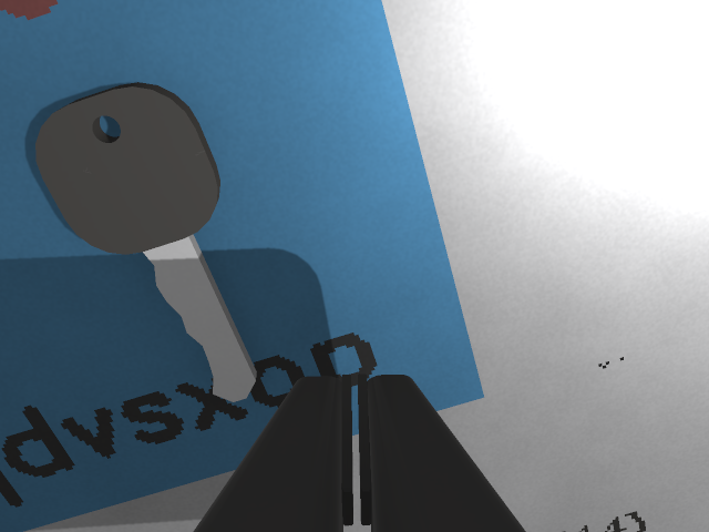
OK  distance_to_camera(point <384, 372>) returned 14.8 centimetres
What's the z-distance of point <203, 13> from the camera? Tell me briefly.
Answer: The camera is 11.2 centimetres from point <203, 13>.
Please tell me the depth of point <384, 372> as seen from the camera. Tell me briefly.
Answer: 14.8 centimetres.
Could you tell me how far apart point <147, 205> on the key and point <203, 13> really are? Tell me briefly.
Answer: I get 3.7 centimetres.
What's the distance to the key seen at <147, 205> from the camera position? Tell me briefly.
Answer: The depth is 12.1 centimetres.
